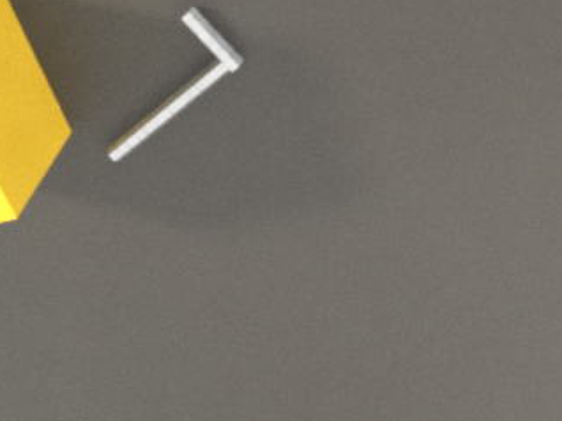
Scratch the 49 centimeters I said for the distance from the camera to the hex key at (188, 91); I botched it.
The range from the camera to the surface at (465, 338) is 22 centimeters.
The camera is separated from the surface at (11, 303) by 23 centimeters.
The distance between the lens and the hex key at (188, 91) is 19 centimeters.
